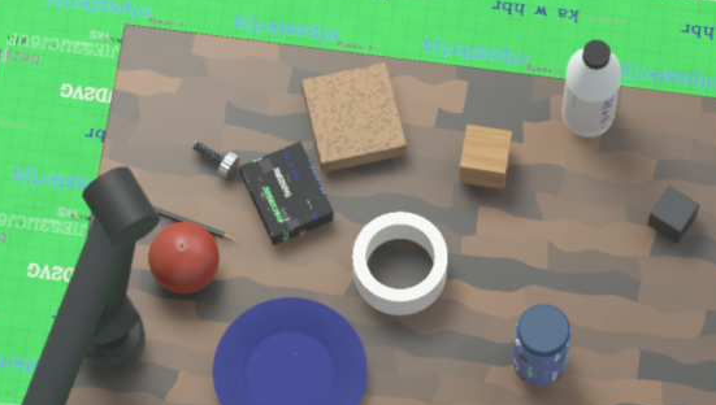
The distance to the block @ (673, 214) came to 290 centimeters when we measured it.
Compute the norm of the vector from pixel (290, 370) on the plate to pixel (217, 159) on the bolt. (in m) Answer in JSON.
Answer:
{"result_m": 0.2}
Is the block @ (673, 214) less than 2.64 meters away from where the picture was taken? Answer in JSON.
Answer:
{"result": false}
